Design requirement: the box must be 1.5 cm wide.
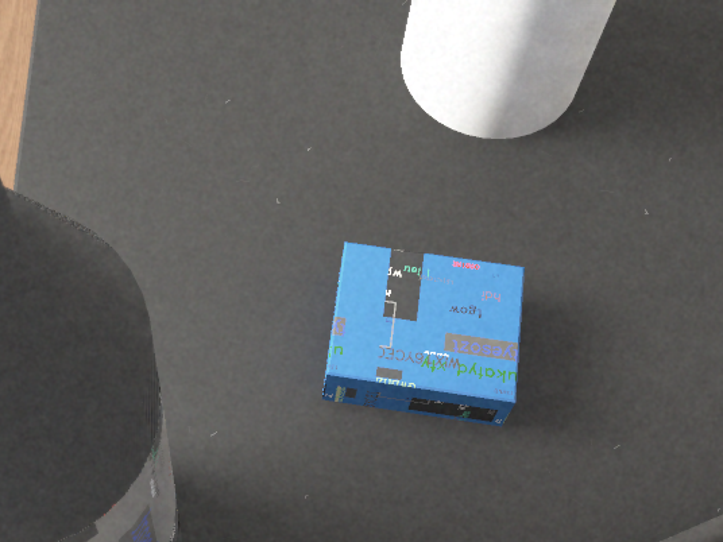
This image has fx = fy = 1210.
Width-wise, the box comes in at 6.9 cm.
